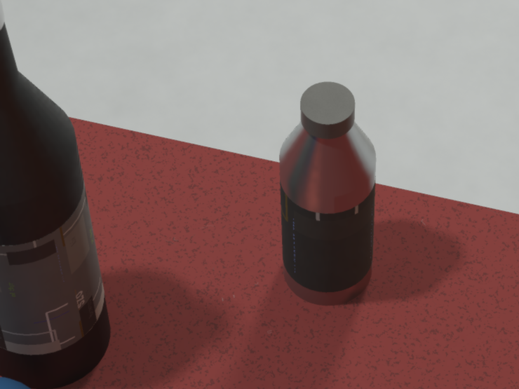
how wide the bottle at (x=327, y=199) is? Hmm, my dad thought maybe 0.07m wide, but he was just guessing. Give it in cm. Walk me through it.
Distance ~ 104.9 cm
Endpoints: (280, 193), (374, 193)
Span in pixels = 374 - 280 = 94 px
Focal length ~ 1840 px
Actual span = distance * span in pixels / focal length = 104.9 * 94 / 1840 = 5.4 cm
